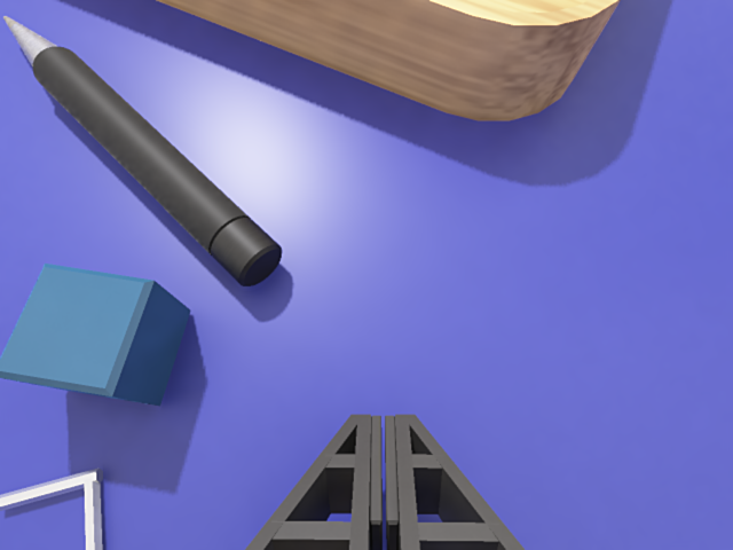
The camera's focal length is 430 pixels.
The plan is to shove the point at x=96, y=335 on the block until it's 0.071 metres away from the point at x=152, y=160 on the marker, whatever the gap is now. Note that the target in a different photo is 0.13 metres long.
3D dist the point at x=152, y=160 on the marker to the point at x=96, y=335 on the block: 0.057 metres
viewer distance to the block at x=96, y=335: 0.097 metres
